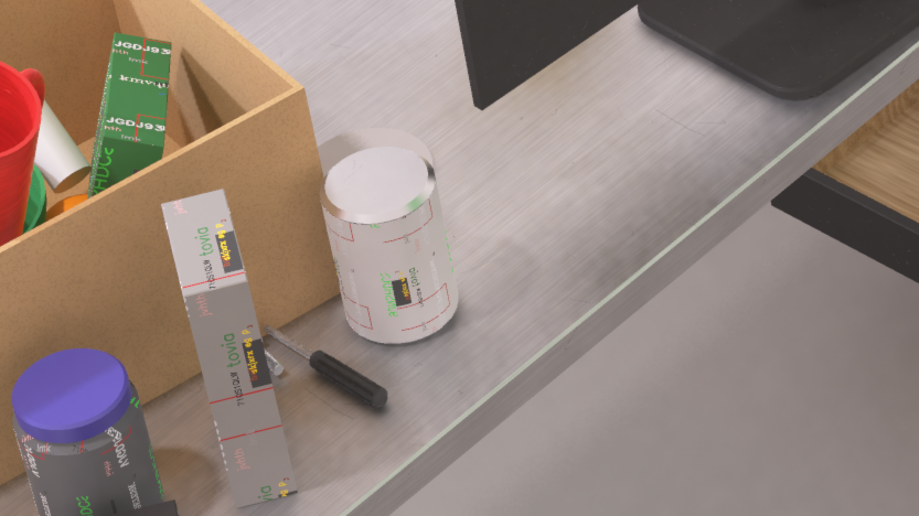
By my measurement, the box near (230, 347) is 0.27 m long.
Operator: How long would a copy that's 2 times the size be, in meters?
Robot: 0.54 m
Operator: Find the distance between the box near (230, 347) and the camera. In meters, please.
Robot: 3.45 m
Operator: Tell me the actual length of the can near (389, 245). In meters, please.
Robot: 0.17 m
